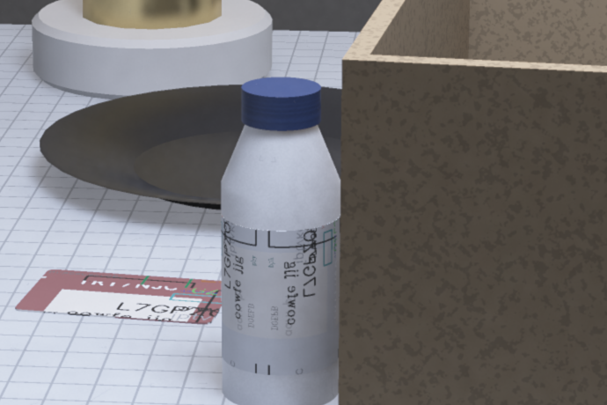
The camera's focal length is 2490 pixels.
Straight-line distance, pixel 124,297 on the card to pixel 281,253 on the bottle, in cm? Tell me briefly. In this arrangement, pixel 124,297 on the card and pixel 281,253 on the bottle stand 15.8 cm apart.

It comes to 15.8 cm.

